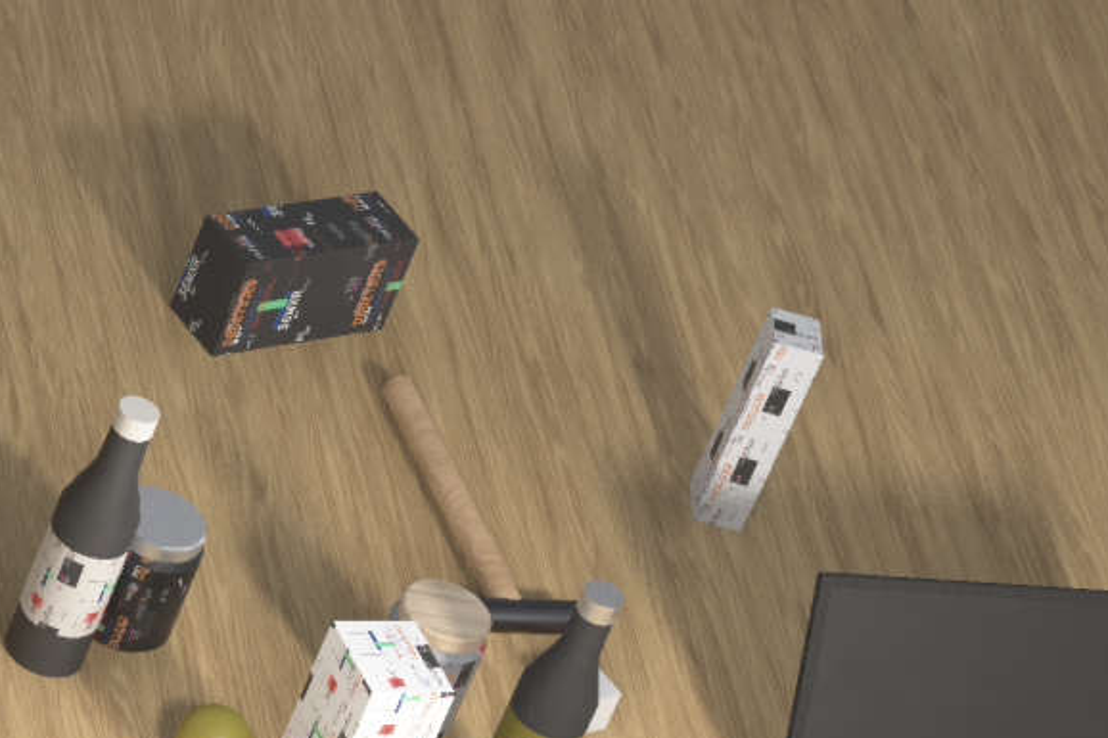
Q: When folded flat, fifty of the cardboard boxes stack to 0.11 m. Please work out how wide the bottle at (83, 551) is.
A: About 0.06 m
